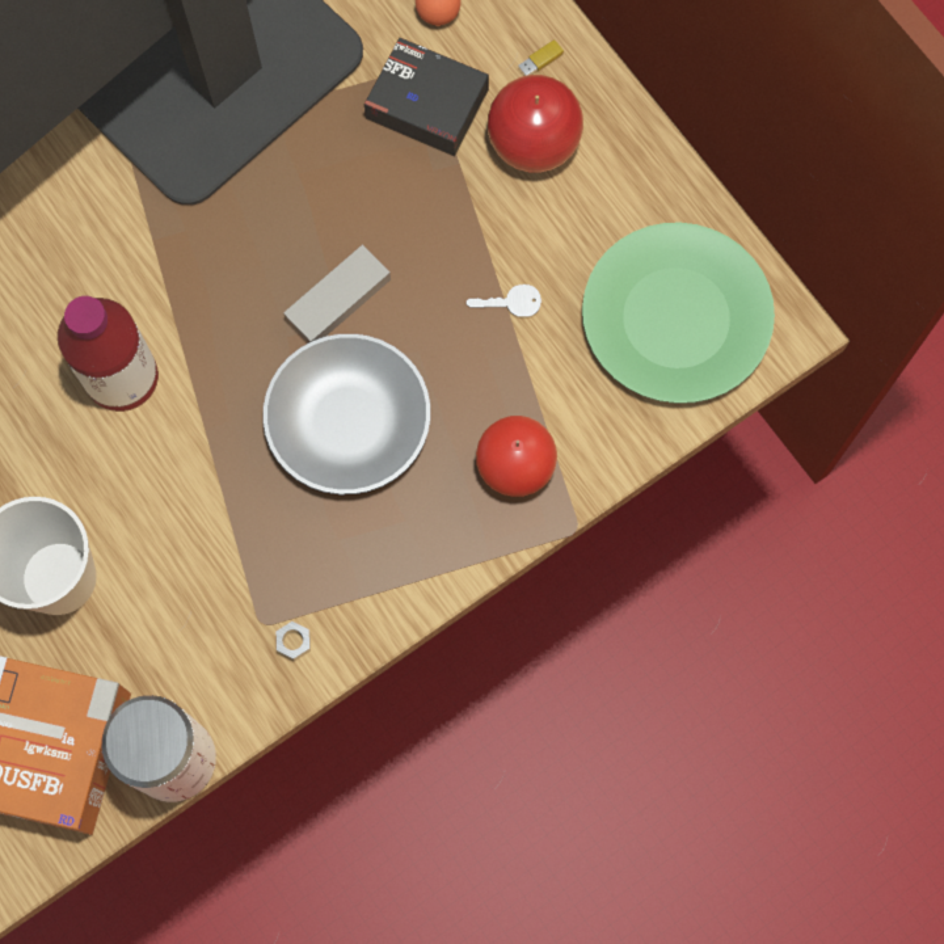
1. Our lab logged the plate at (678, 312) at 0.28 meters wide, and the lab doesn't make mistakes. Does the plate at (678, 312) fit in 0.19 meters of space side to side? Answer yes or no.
No
